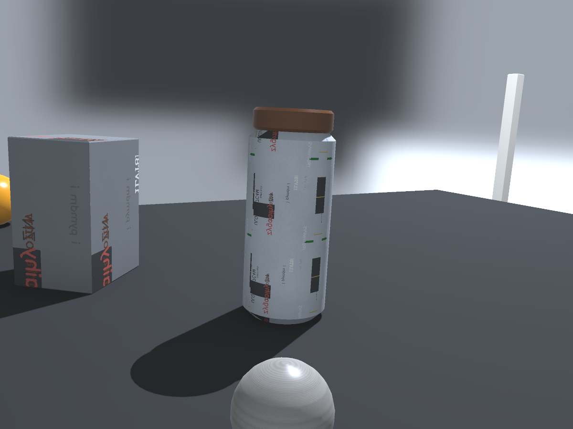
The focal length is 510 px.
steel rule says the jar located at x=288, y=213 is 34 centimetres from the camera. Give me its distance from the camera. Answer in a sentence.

The answer is 34 centimetres.

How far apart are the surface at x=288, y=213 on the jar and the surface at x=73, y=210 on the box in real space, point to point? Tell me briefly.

16.9 centimetres

